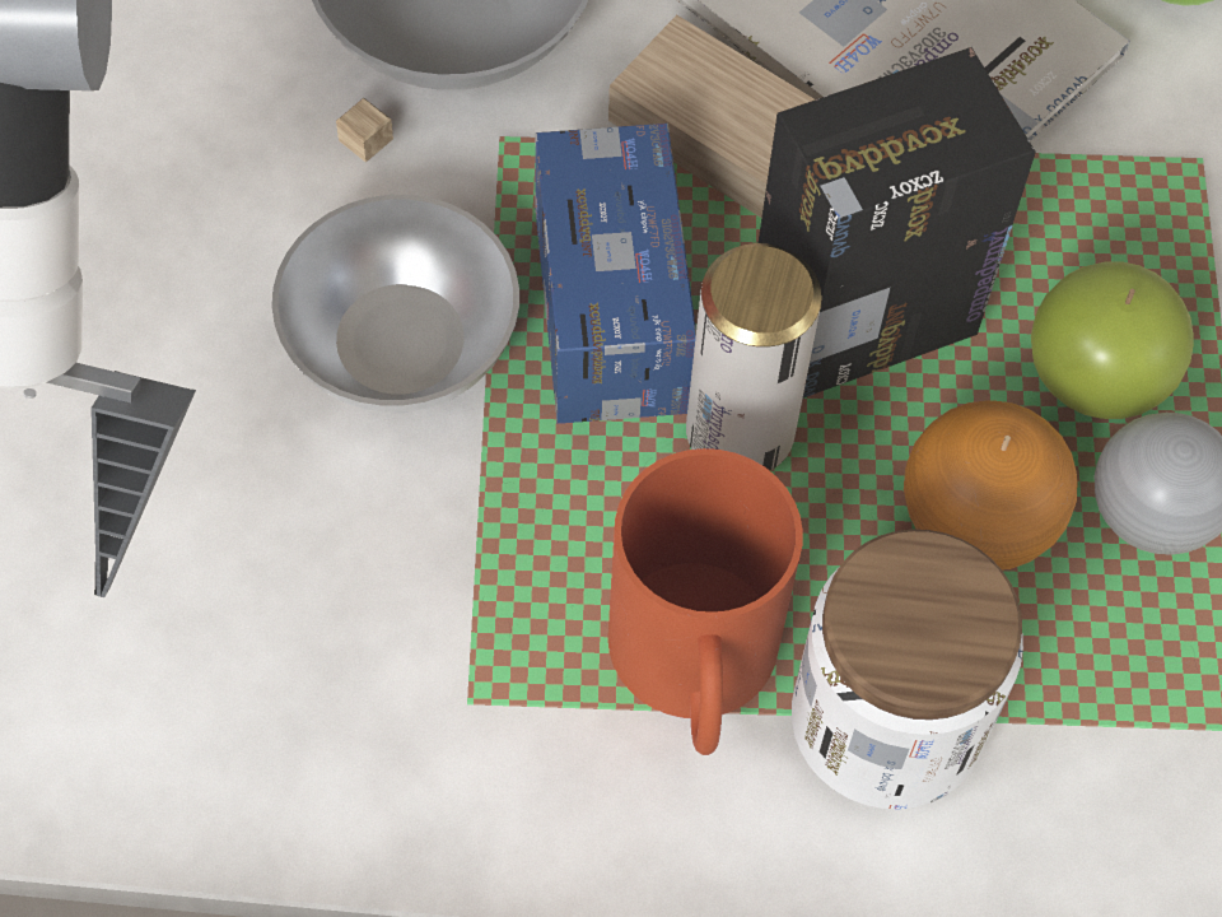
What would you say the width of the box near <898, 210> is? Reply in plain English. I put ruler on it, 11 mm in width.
It looks closer to 10.9 cm, so I'd double-check that 11 mm.
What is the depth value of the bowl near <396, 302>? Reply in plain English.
Close to 117.4 cm.
